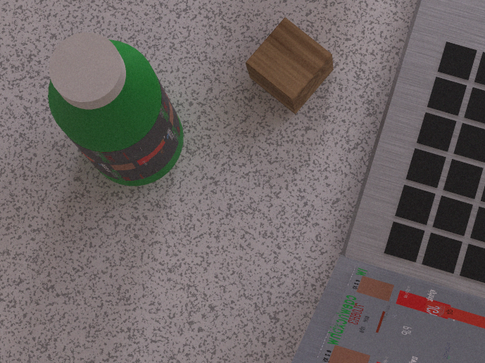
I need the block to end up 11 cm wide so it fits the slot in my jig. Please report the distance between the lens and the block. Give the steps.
Physical size ~ 3.6 cm
Opposite edges: (262, 43), (317, 87)
Apparent size = sqrt((317 - 262)**2 + (87 - 43)**2) = 70 px
Focal length ~ 1530 px
Depth = focal length * physical size / apparent size = 1530 * 3.6 / 70 = 78.7 cm
